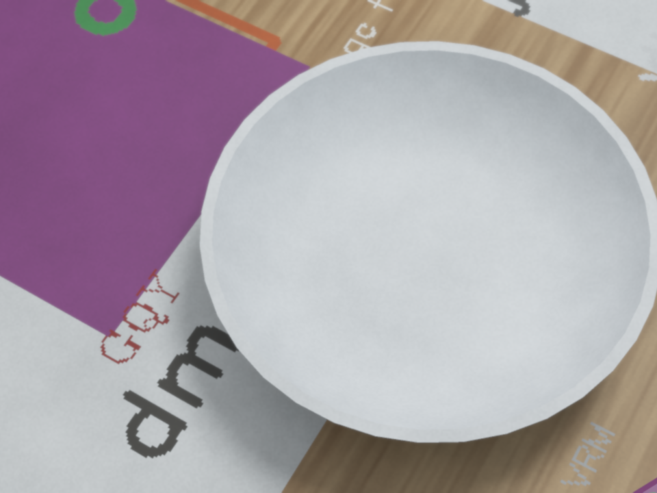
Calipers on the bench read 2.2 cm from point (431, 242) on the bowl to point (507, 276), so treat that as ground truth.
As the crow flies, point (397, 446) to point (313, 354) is 3.1 cm.
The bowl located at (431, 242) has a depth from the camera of 31.6 cm.
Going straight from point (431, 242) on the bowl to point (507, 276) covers 2.2 cm.
